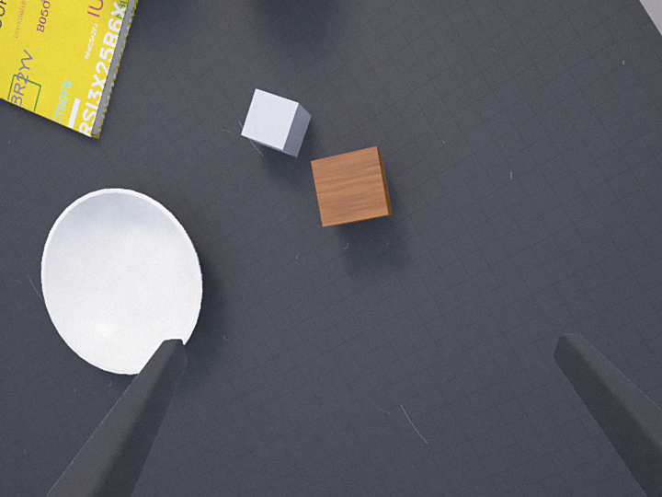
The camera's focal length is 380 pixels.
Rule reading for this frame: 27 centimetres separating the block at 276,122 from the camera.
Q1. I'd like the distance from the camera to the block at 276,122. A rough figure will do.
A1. 27 centimetres

